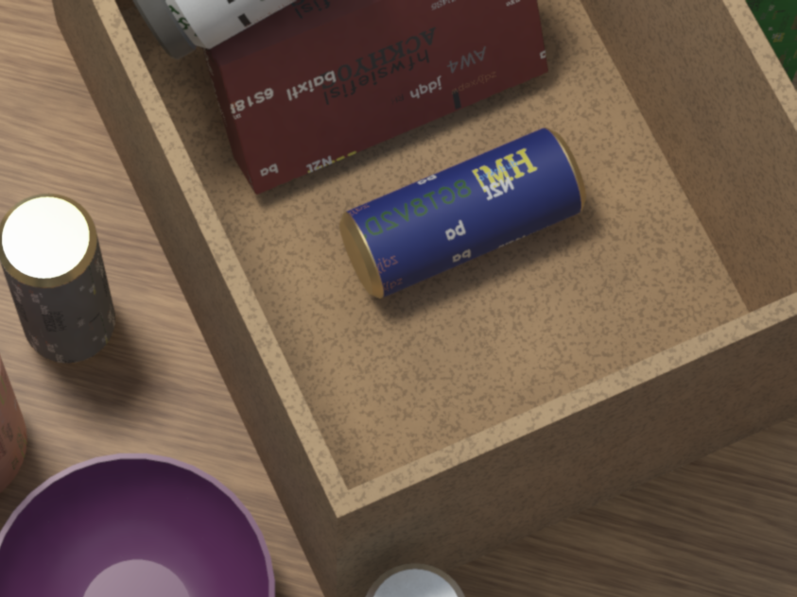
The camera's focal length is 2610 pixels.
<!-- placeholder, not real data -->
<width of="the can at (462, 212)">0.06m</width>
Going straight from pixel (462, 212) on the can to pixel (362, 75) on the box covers 0.1m.
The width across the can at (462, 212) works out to 0.05m.
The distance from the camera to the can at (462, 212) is 1.46m.
